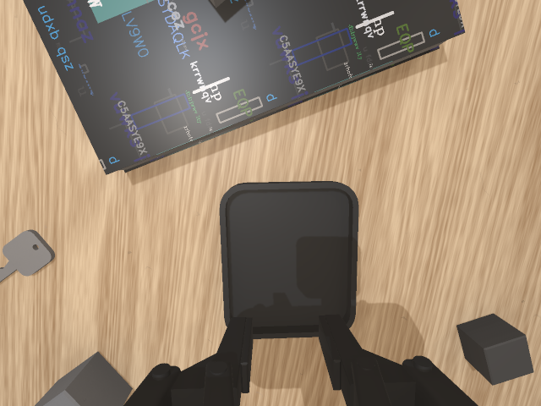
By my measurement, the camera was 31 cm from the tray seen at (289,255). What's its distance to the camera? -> 31 cm
